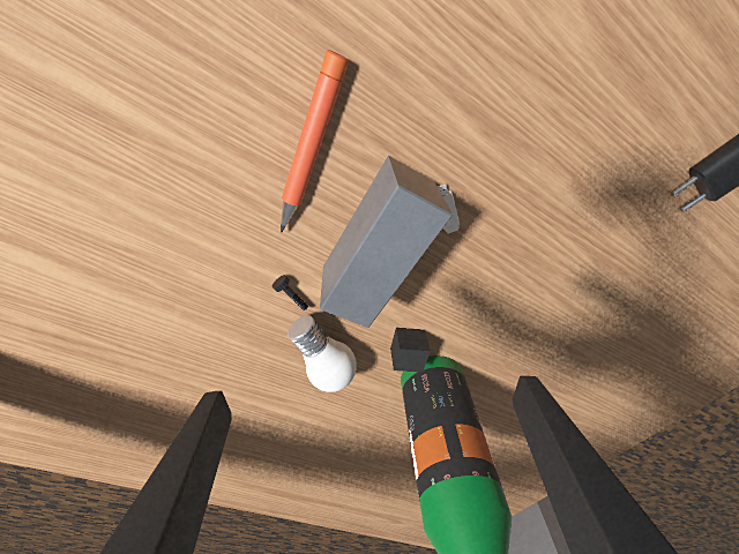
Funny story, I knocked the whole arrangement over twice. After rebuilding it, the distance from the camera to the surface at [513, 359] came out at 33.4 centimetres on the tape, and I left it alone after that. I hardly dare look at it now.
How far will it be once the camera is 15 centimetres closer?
18.4 centimetres.

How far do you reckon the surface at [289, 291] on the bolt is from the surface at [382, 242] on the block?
Roughly 9.8 centimetres.

